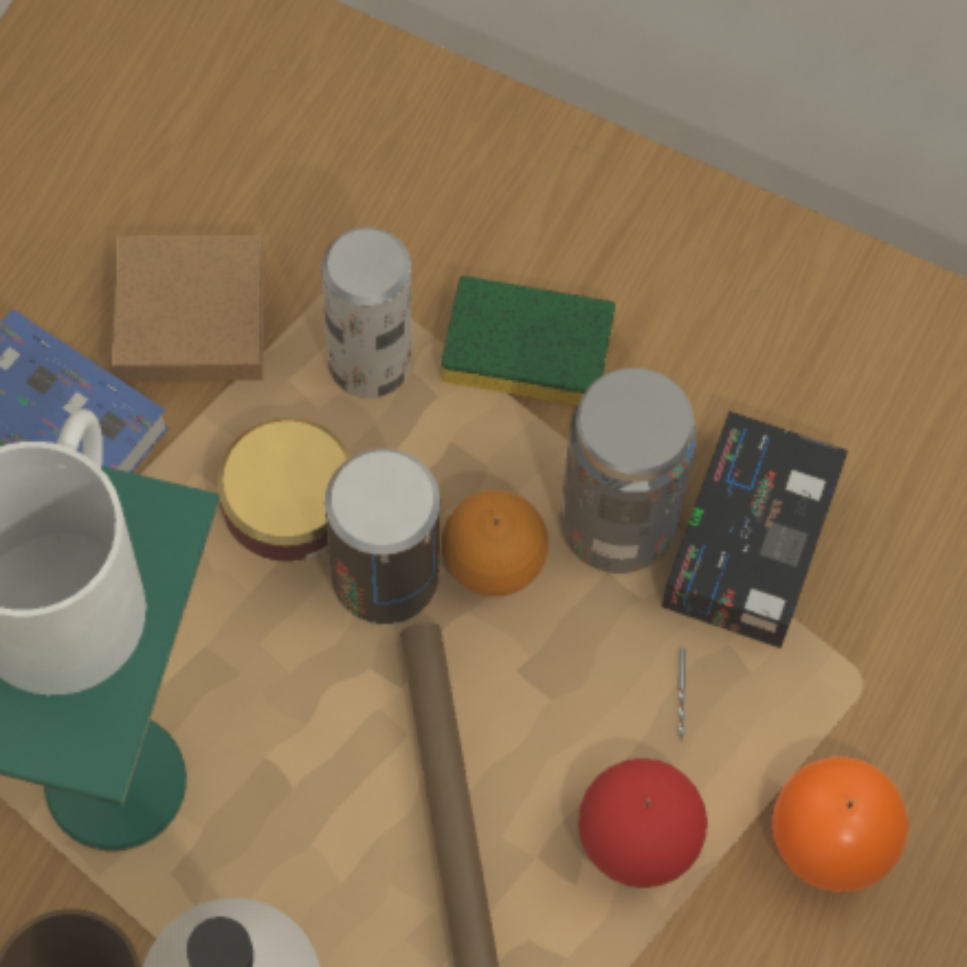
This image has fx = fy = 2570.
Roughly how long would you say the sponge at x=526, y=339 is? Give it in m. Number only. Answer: 0.1
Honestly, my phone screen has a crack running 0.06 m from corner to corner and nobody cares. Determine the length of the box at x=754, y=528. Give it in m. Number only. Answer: 0.13
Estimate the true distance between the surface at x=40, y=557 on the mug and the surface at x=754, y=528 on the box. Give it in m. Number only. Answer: 0.48
